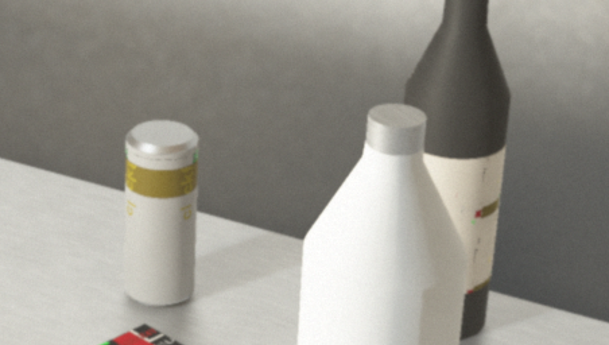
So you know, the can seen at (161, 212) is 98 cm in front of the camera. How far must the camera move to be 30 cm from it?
68 cm.
